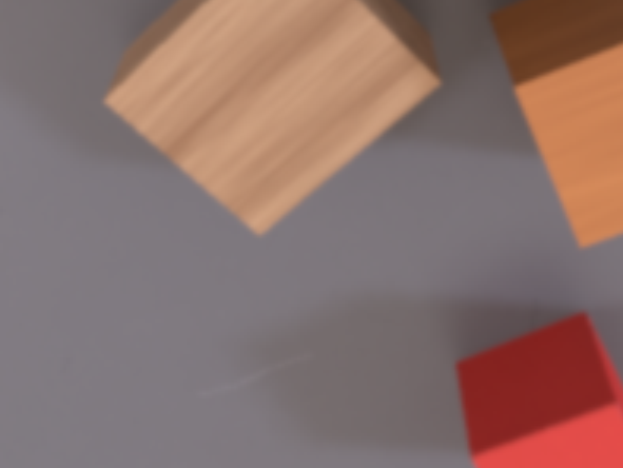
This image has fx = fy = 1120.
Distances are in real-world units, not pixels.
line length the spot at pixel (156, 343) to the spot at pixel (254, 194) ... 67 mm
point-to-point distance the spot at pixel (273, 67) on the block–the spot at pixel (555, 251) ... 88 mm
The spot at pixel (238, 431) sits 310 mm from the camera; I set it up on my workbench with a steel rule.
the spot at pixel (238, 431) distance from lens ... 310 mm
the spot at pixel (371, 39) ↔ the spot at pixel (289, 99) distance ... 21 mm
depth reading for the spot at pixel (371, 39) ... 221 mm
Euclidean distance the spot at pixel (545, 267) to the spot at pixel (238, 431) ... 95 mm
